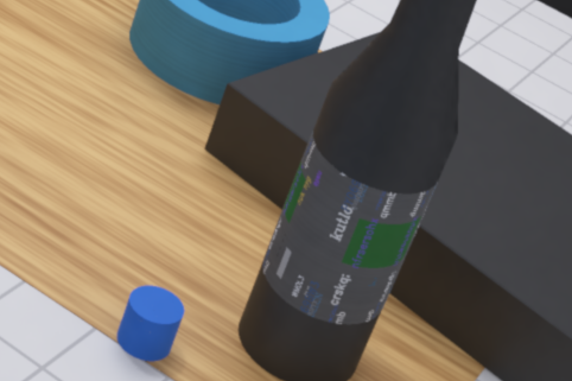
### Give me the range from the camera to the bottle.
about 71.2 cm

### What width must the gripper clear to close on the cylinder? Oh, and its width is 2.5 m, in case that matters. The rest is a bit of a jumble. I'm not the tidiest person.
2.5 m can't be right. It looks like about 2.5 cm.

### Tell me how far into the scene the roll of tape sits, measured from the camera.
about 94.9 cm

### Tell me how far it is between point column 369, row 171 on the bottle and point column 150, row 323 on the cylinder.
about 12.3 cm

